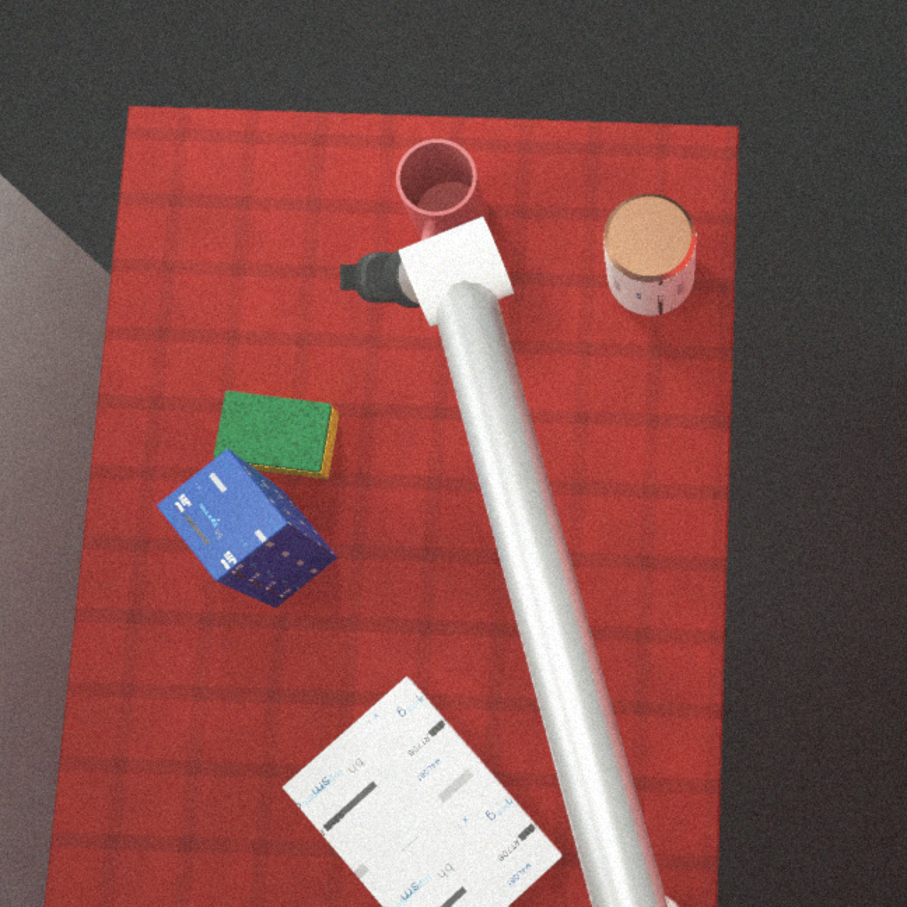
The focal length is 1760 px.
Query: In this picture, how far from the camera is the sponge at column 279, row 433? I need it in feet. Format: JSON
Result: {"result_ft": 4.7}
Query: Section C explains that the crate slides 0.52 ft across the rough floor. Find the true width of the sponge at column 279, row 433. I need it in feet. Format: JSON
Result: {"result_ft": 0.2}
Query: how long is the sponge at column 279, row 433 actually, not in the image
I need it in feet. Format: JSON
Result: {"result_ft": 0.3}
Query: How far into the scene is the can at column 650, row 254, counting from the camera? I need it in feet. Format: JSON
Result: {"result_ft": 4.6}
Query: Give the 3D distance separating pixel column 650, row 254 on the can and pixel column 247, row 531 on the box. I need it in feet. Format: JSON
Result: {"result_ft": 1.2}
